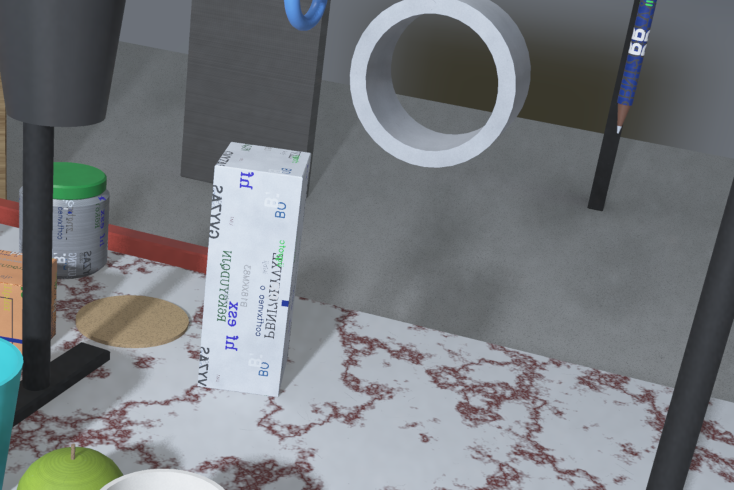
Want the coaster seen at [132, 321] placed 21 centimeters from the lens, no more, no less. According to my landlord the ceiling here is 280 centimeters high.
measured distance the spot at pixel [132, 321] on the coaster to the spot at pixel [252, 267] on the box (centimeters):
18.9
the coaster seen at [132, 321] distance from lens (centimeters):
90.1
